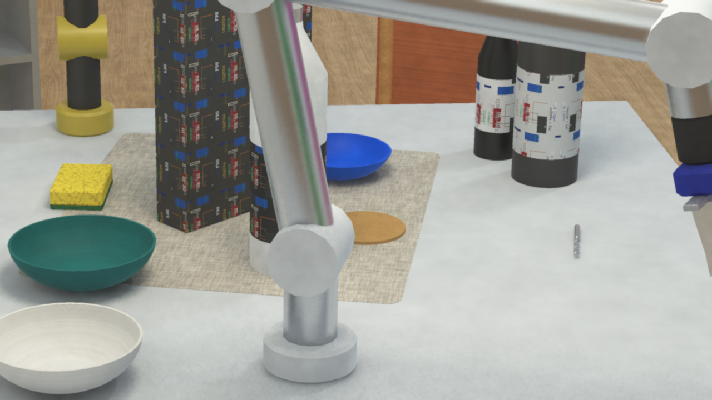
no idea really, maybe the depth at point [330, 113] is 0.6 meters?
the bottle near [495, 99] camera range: 2.5 meters.
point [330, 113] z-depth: 2.7 meters.
